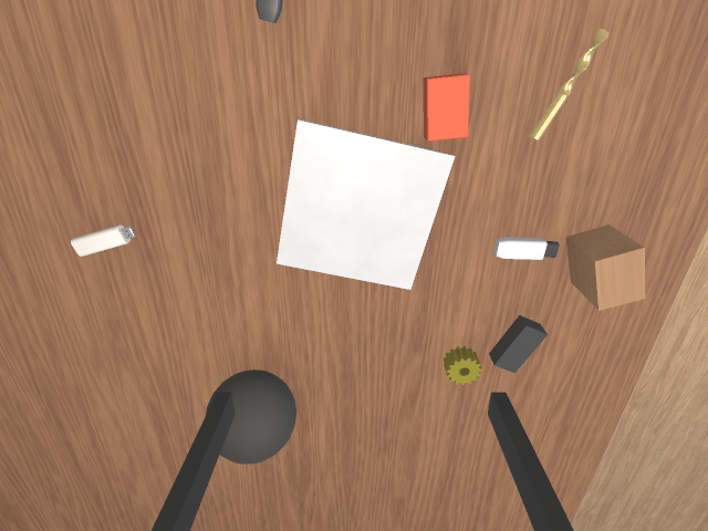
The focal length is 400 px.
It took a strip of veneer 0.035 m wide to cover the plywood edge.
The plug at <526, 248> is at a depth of 0.287 m.
